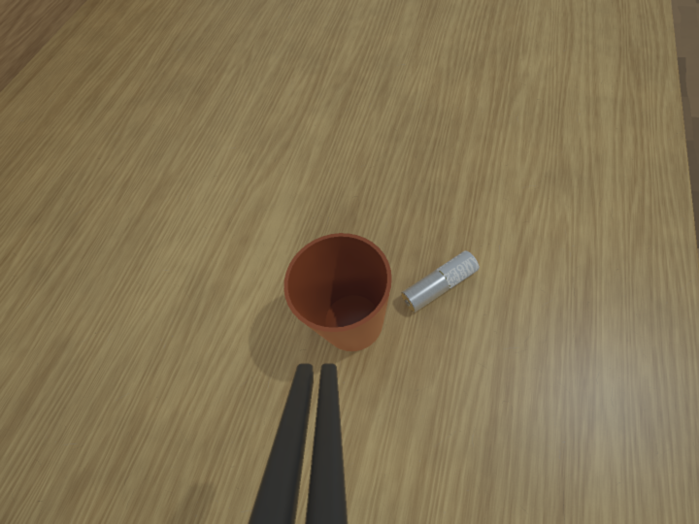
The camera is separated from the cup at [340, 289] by 36 cm.
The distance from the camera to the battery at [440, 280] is 35 cm.
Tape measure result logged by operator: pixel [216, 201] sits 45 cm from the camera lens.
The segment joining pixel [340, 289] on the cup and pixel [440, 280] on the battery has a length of 9 cm.
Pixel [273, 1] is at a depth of 63 cm.
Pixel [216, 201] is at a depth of 45 cm.
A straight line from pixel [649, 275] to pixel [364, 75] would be 39 cm long.
